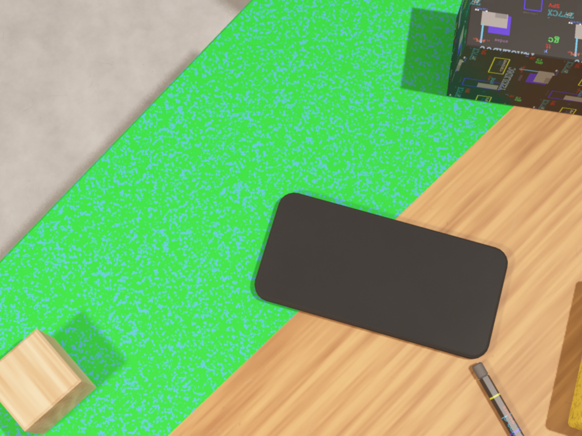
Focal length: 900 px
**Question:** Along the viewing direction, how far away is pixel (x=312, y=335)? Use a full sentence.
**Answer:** The distance between the lens and pixel (x=312, y=335) is 0.575 metres.

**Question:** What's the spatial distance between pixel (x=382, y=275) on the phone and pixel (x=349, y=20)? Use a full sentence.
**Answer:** As the crow flies, pixel (x=382, y=275) on the phone to pixel (x=349, y=20) is 0.187 metres.

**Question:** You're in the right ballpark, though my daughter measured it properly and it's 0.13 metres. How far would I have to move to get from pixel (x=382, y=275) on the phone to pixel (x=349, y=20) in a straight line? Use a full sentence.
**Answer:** In the real scene, pixel (x=382, y=275) on the phone and pixel (x=349, y=20) are separated by 0.13 metres, point to point.

